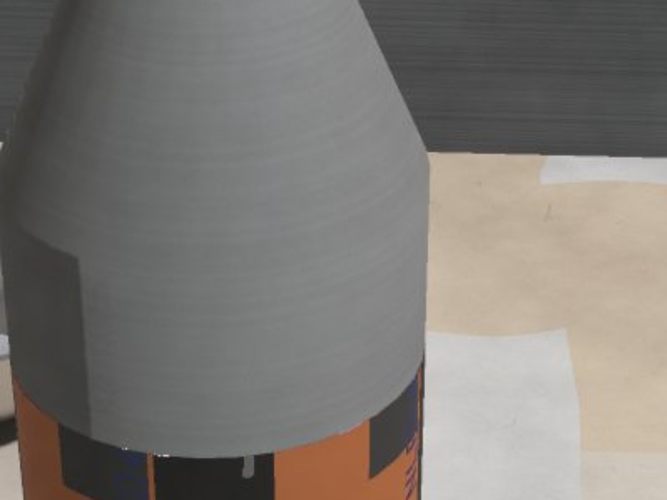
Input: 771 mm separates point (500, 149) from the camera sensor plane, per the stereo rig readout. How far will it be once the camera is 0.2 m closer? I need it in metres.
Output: 0.571 m
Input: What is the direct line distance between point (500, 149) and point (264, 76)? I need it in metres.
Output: 0.519 m
